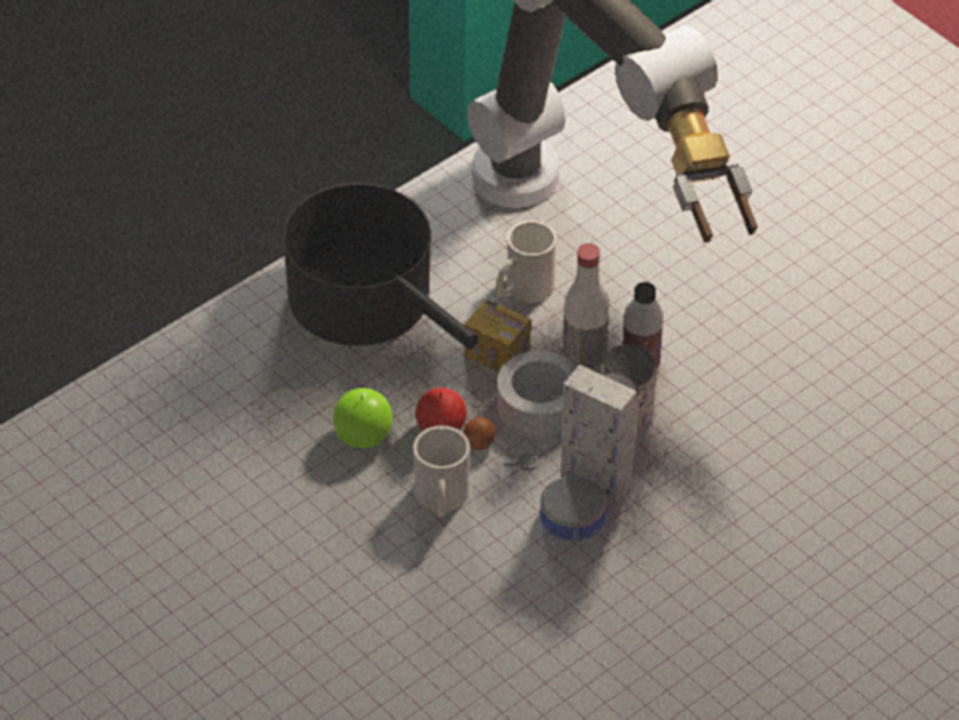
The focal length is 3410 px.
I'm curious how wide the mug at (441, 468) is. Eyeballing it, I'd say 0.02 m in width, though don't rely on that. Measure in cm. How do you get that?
Distance from the camera ≈ 436.4 cm
Edges: (414, 471), (468, 471)
Size in pixels = 468 - 414 = 54 px
Physical size = distance from the camera × size in pixels / focal length = 436.4 × 54 / 3410 = 6.9 cm
